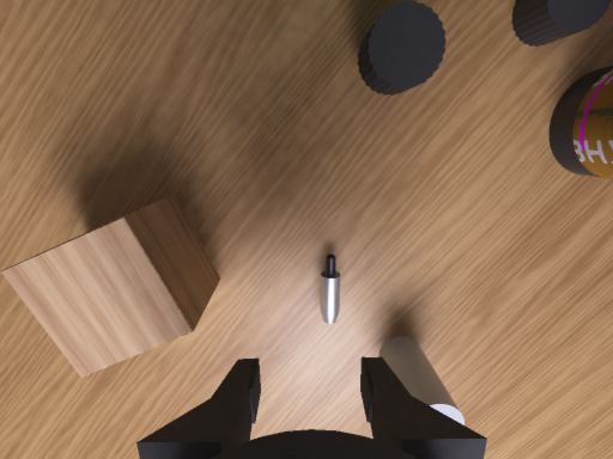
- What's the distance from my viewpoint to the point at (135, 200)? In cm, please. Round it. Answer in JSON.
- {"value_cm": 17}
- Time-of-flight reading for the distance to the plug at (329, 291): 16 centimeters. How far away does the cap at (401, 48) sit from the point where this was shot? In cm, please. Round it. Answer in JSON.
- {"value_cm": 12}
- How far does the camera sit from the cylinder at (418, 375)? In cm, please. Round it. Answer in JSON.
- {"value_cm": 15}
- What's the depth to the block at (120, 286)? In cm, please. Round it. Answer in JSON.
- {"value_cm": 11}
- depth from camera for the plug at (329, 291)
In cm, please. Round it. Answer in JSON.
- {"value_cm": 16}
